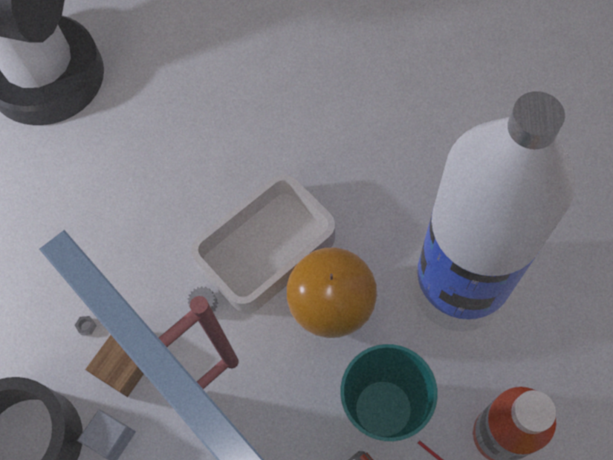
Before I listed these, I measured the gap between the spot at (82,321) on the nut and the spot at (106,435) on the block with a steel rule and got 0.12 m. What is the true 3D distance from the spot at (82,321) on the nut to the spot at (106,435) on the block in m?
0.12 m
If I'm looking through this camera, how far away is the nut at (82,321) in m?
0.709 m
